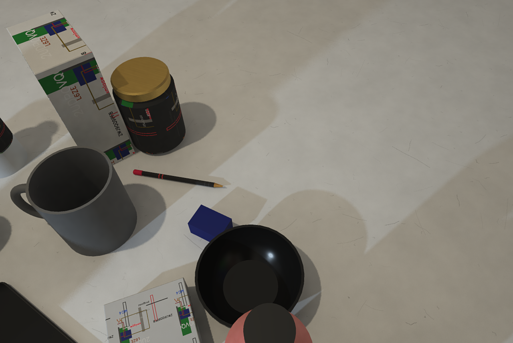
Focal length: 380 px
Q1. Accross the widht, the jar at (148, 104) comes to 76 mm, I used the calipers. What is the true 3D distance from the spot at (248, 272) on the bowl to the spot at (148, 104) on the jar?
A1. 234 mm.

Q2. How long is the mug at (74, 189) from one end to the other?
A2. 129 mm.

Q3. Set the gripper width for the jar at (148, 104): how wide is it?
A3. 76 mm.

